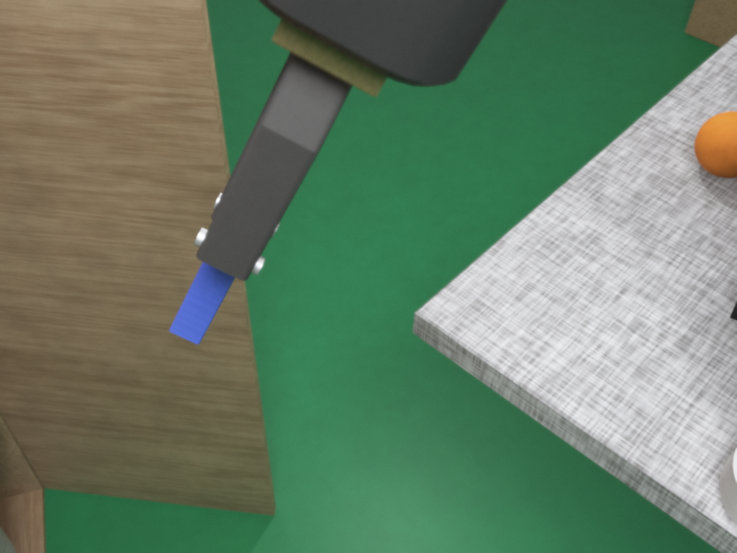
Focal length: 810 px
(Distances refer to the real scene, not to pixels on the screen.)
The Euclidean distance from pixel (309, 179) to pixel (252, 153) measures 165.8 centimeters.
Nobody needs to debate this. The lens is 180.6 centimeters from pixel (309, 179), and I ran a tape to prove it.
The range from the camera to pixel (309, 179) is 180.6 centimeters.
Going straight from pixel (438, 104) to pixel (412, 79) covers 190.9 centimeters.
